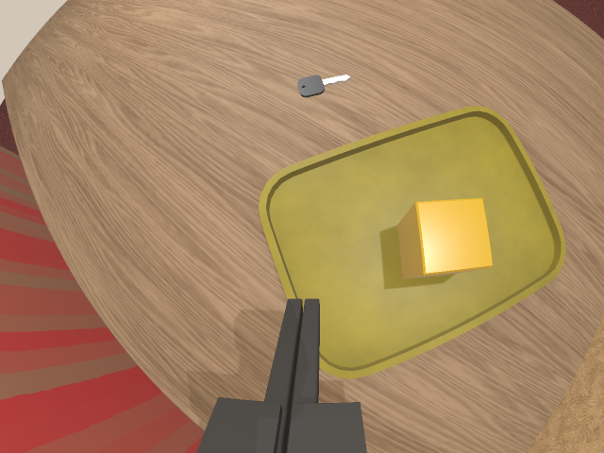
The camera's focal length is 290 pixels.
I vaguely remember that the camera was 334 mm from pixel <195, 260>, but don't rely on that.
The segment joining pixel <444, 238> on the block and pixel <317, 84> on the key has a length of 216 mm.
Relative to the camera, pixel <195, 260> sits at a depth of 271 mm.
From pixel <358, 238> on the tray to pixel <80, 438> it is 483 mm.
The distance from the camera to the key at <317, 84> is 290 mm.
